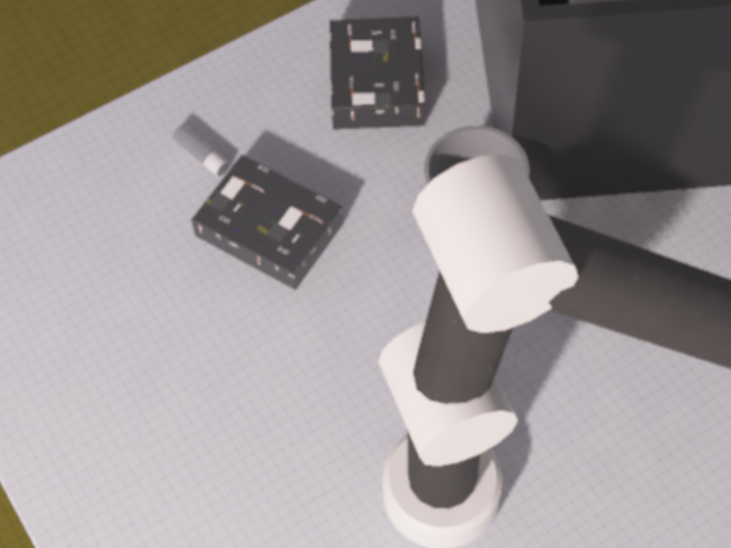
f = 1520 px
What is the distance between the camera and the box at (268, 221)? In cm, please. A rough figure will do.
111 cm
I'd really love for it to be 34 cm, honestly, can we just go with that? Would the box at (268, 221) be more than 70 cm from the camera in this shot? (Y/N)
Y
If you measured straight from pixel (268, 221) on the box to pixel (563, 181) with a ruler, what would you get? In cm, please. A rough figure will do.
22 cm
